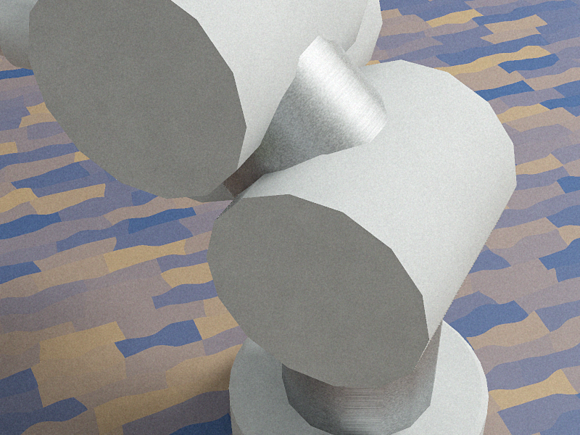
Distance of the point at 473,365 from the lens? around 0.568 meters
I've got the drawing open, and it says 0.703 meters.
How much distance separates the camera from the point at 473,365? 0.703 meters
